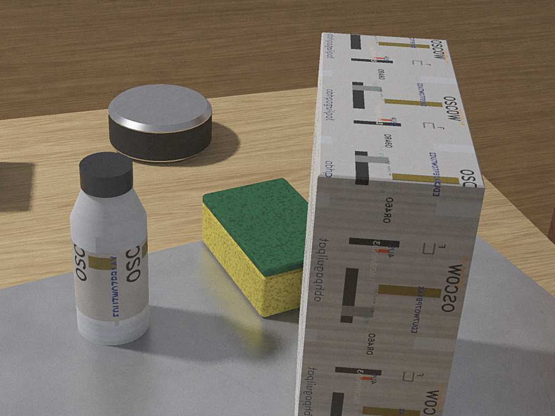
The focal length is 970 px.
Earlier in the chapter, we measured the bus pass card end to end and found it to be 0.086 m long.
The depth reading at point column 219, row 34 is 3.322 m.
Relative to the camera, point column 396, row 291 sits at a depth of 0.409 m.
